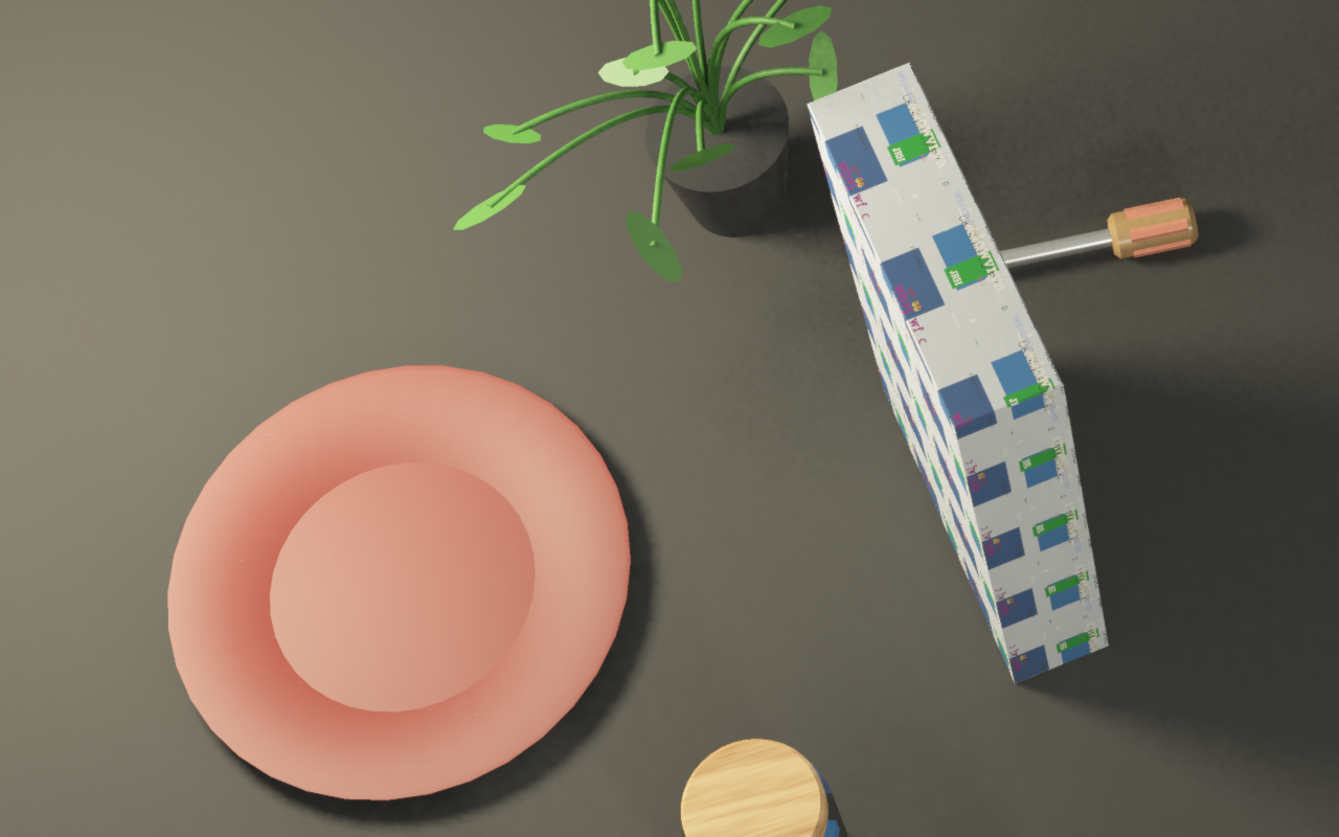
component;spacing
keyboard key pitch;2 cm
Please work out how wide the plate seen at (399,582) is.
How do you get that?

Depth ≈ 196.8 cm
Edges: (186, 688), (611, 476)
Size in the image = sqrt((611 - 186)^2 + (688 - 476)^2) = 475 px
Focal length ≈ 3630 px
Actual size = depth * size in the image / focal length = 196.8 * 475 / 3630 = 25.8 cm
